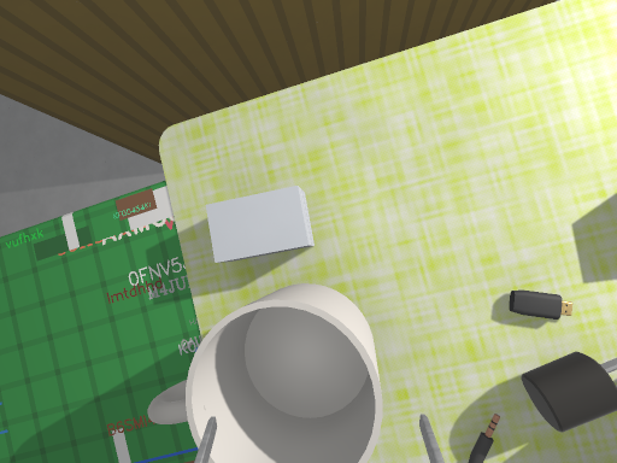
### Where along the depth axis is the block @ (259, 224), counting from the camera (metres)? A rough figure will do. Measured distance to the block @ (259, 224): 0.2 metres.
0.2 metres

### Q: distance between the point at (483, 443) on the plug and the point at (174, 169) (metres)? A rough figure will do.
0.24 metres

